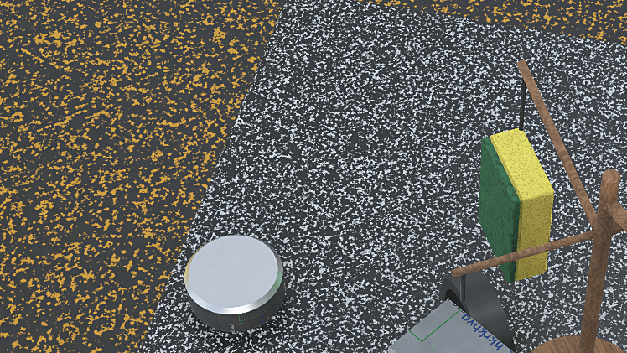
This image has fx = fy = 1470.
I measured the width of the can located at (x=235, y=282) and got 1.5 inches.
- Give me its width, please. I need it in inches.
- 1.5 inches
